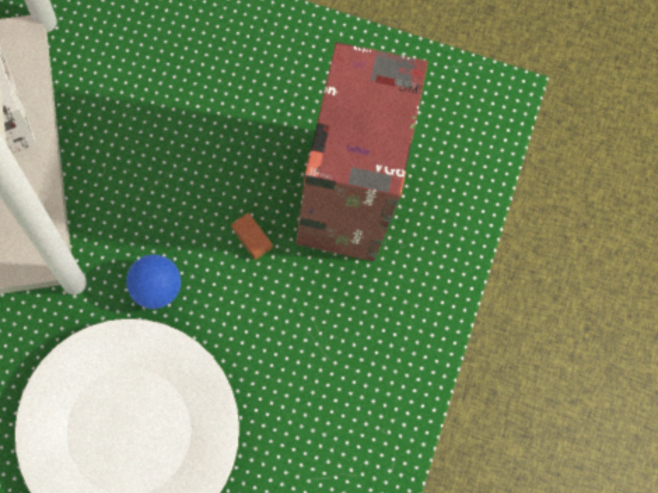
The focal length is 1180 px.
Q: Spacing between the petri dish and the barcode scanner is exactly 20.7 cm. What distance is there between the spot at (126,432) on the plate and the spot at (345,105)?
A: 31.2 cm
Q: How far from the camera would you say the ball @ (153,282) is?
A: 90.9 cm
